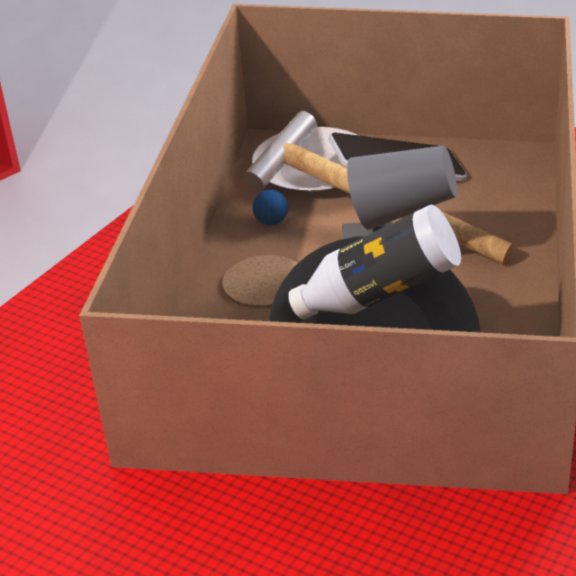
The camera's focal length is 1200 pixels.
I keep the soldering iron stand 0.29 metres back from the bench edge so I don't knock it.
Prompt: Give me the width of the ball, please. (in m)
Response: About 0.04 metres

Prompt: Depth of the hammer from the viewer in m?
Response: About 1.33 metres

